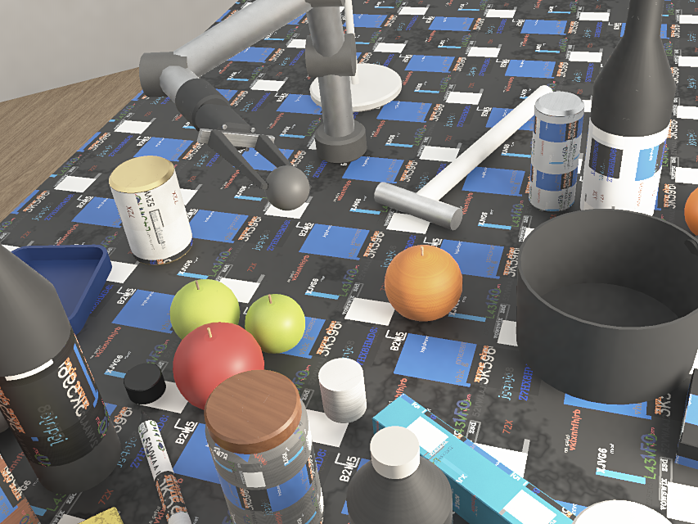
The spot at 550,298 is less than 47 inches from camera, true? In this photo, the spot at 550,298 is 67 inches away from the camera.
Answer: no
